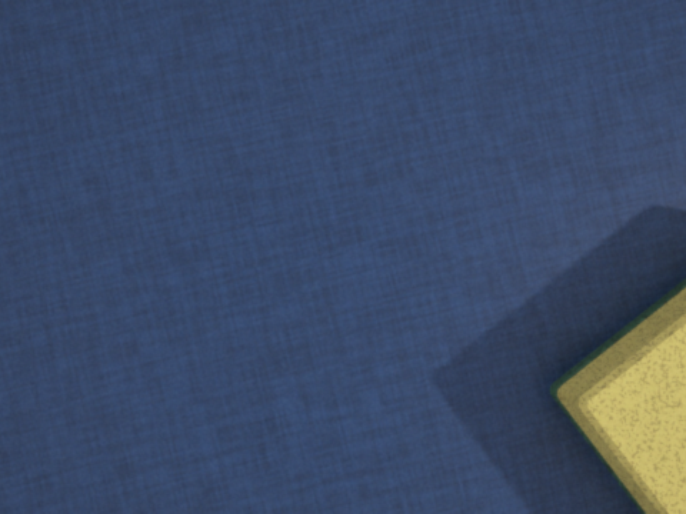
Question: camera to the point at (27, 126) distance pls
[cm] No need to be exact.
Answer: 23 cm.

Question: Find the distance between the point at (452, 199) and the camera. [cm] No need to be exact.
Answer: 24 cm.

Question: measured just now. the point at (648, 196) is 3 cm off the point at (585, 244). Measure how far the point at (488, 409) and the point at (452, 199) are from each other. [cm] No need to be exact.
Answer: 8 cm.

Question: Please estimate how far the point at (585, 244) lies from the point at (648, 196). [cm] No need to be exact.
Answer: 3 cm.

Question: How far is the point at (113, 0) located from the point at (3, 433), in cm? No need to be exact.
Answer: 16 cm.

